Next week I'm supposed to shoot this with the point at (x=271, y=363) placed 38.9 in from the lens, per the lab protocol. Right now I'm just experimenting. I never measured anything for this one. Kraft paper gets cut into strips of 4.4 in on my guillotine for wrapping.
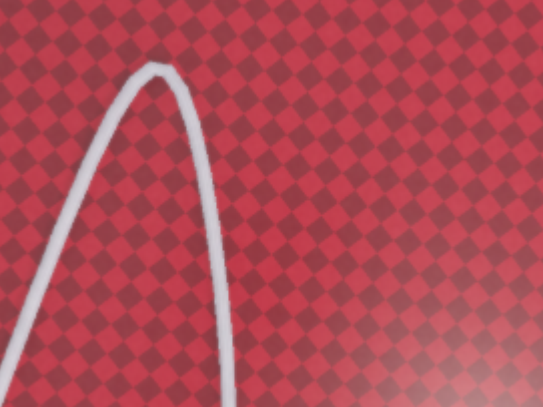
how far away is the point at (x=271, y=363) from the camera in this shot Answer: Roughly 13.9 in from the viewpoint.
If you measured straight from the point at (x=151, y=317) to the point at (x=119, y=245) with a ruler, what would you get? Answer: Around 1.2 in.
